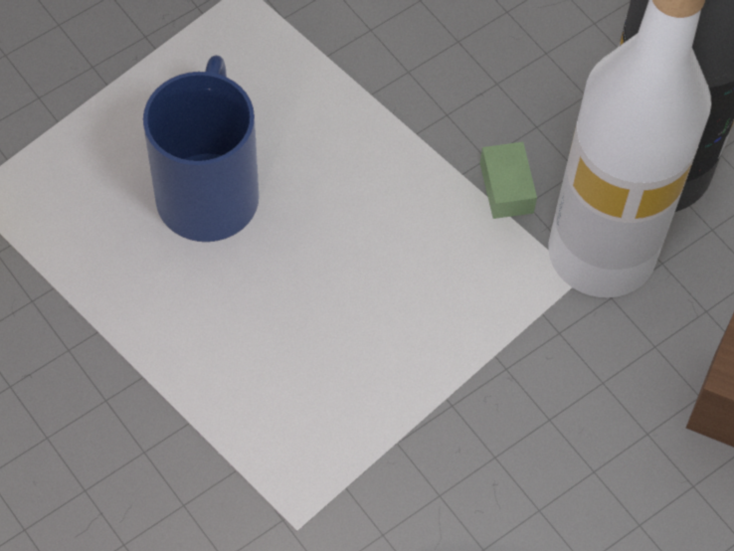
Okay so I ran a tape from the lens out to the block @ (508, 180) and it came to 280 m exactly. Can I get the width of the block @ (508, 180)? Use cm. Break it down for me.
280 m can't be right, so I'll go by the picture.
Depth ≈ 123.2 cm
Edges: (486, 185), (530, 175)
Size in the image = √((530 − 486)² + (185 − 175)²) = 45 px
Focal length ≈ 1770 px
True size = depth × size in the image ÷ focal length = 123.2 × 45 ÷ 1770 = 3.1 cm
